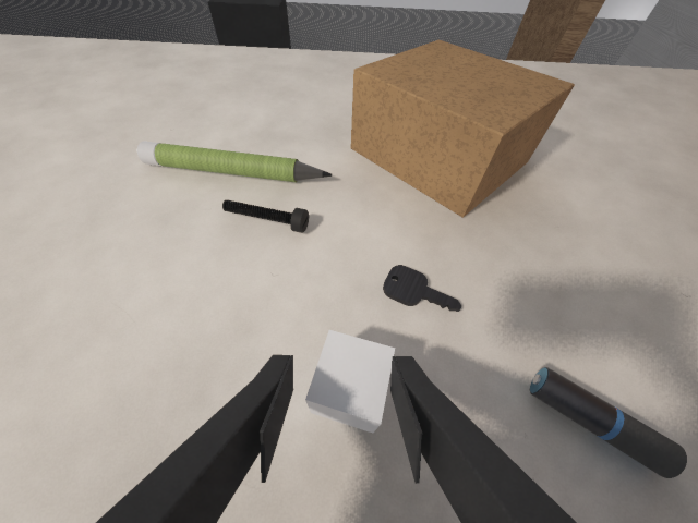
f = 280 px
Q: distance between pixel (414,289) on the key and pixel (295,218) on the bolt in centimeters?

about 8.3cm

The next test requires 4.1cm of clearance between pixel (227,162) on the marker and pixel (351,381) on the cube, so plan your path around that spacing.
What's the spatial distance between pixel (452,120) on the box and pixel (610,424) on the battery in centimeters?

about 16.2cm

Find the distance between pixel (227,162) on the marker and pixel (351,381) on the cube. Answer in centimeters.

about 17.9cm

